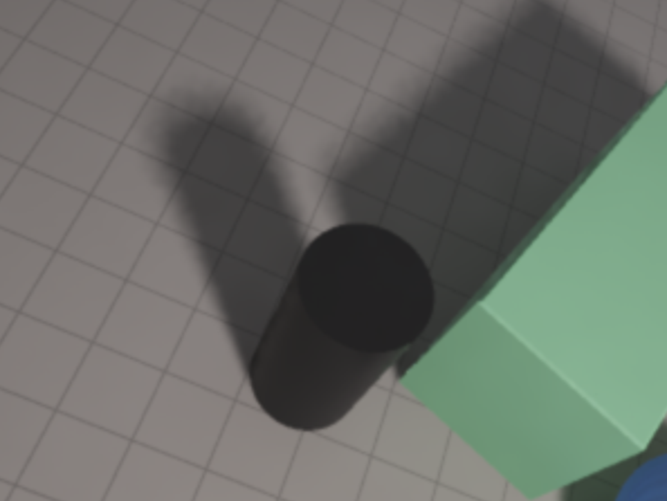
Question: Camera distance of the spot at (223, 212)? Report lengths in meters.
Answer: 0.317

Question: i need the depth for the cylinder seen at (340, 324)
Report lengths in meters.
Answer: 0.222

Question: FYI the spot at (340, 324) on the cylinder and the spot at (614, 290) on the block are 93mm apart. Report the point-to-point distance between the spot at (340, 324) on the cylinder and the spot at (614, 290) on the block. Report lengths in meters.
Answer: 0.093

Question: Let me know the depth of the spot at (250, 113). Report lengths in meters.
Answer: 0.342

